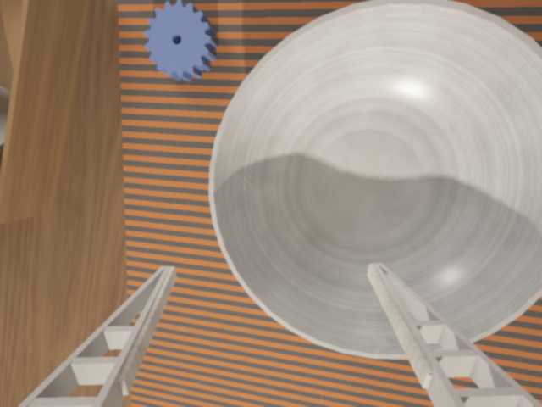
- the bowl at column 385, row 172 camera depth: 0.213 meters
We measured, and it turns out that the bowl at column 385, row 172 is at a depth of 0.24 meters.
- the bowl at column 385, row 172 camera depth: 0.24 meters
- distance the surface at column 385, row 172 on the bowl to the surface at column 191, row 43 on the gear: 0.186 meters
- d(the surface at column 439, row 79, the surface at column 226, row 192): 0.166 meters
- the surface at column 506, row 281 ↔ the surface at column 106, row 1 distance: 0.38 meters
